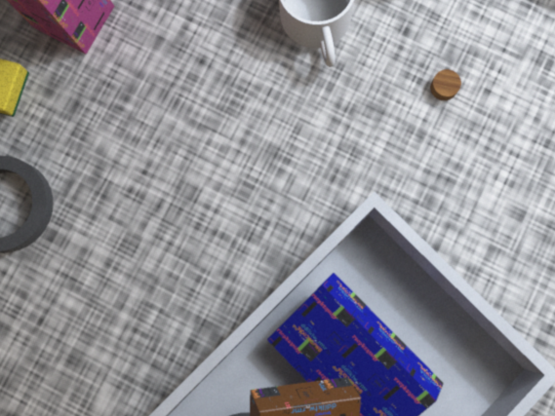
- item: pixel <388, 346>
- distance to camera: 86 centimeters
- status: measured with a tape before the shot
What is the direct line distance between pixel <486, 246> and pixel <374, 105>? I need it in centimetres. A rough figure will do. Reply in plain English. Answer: 23 centimeters
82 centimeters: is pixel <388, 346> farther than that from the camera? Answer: Yes
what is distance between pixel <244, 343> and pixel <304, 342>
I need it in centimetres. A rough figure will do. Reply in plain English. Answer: 9 centimeters
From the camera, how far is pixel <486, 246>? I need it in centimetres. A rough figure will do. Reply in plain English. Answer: 95 centimeters from the camera.
